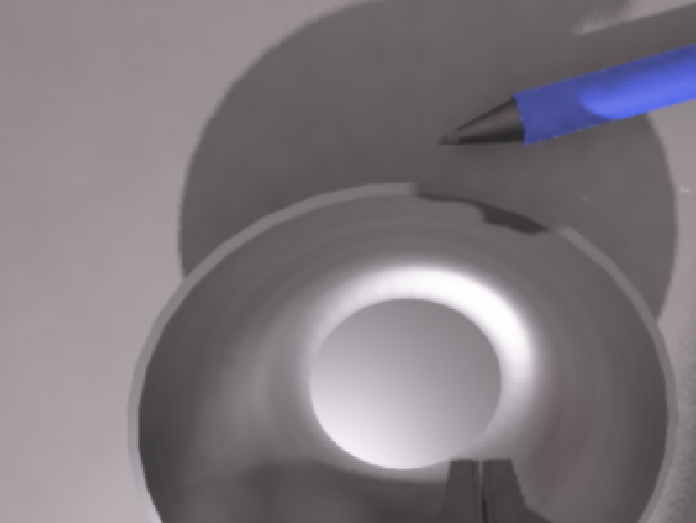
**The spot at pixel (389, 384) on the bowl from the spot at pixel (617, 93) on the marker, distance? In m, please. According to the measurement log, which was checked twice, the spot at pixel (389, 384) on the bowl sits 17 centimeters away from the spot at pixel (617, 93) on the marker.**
0.17 m.

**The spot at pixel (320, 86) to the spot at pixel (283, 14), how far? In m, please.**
Approx. 0.032 m.

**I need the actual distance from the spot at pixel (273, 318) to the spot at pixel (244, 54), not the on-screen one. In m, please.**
Approx. 0.114 m.

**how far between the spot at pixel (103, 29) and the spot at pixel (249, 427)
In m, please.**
Approx. 0.185 m.

